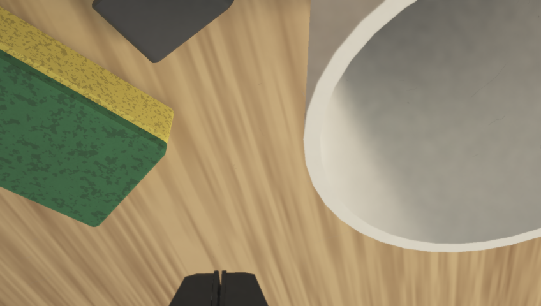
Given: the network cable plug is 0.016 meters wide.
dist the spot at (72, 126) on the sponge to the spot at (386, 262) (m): 0.19
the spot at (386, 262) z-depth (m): 0.29
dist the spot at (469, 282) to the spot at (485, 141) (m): 0.21
